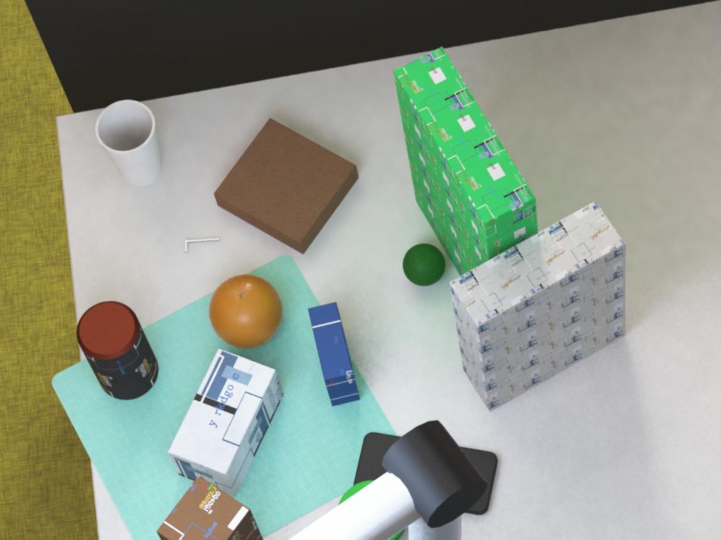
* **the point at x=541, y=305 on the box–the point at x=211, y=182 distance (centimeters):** 48
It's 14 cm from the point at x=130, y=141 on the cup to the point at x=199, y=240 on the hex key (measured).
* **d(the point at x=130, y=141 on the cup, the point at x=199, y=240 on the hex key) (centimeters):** 14
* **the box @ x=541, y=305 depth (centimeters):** 235
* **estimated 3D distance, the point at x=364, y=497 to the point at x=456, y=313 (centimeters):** 41
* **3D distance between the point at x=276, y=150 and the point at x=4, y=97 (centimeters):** 94
